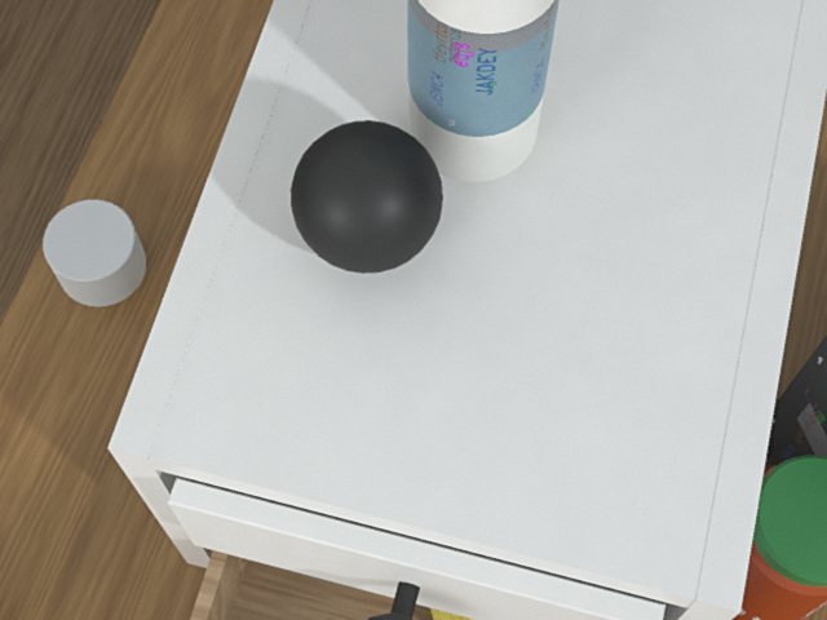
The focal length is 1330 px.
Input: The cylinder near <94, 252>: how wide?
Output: about 0.053 m
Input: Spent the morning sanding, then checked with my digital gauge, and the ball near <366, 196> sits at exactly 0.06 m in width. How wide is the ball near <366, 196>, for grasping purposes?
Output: 0.06 m
